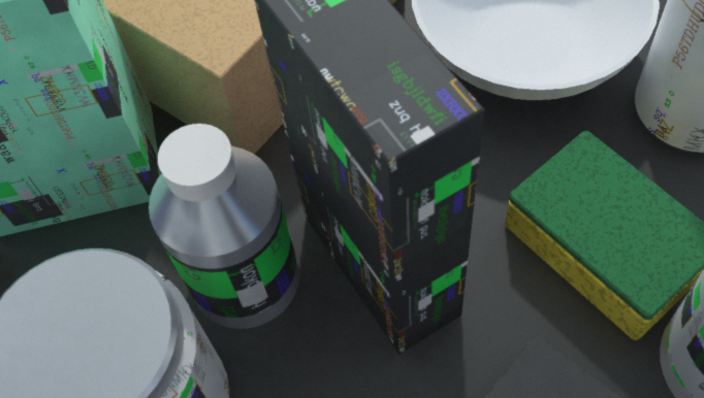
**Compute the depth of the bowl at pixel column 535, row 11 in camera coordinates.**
about 20.9 in

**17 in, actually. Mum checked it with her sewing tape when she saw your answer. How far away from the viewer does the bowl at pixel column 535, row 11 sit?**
17 in

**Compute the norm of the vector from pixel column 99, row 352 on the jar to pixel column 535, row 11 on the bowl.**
about 10.8 in

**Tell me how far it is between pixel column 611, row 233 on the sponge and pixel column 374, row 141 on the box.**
about 6 in

